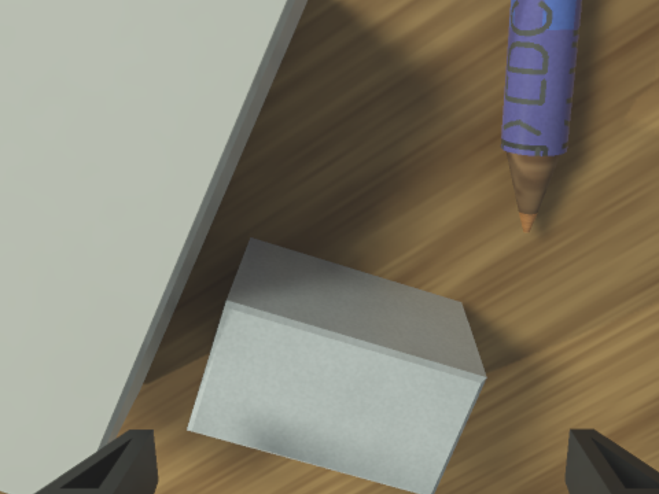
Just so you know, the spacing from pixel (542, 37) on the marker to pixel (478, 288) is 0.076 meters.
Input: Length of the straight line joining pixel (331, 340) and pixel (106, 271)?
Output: approximately 0.053 meters
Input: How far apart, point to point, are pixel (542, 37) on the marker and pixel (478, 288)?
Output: 0.076 meters
